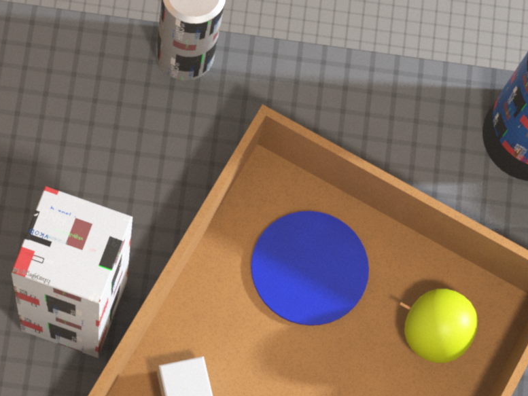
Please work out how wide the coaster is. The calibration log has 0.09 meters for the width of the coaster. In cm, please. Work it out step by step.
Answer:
Actual size = 9.0 cm (given)
Answer: 9.0 cm
